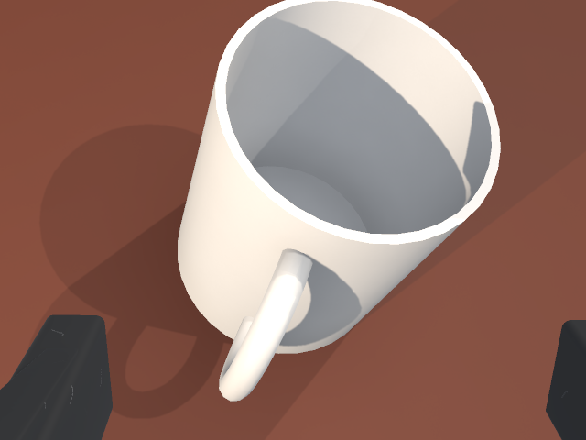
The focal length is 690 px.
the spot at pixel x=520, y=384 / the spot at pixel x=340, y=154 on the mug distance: 0.129 m
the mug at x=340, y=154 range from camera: 0.301 m
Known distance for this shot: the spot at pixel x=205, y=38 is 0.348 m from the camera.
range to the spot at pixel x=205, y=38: 0.348 m
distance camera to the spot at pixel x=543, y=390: 0.307 m
